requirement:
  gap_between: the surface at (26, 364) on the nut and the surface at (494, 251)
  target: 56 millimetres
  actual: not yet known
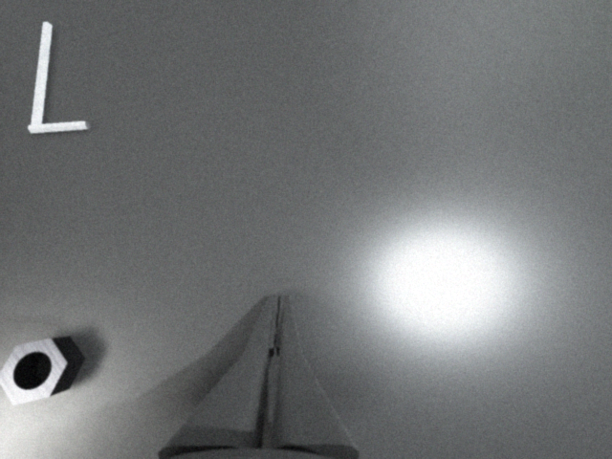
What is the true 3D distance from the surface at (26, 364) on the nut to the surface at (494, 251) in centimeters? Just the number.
19.9
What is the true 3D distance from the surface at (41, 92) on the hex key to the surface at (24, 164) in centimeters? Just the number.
3.8
